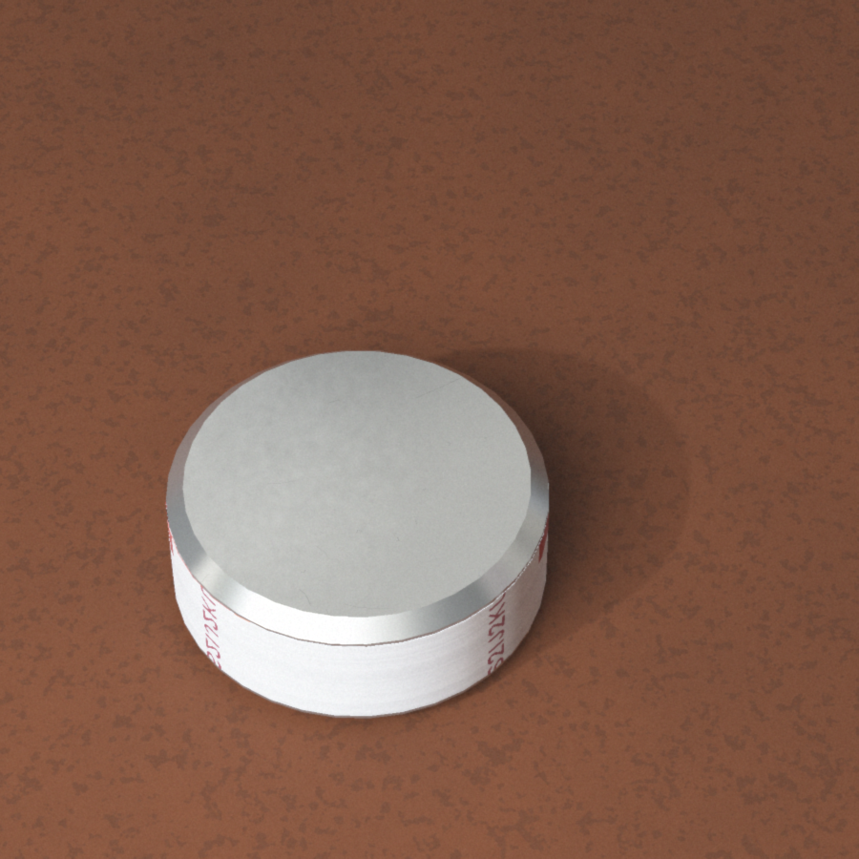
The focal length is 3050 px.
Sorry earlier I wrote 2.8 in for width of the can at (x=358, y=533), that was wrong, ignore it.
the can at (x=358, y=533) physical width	3.3 in
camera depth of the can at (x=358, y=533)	26.1 in
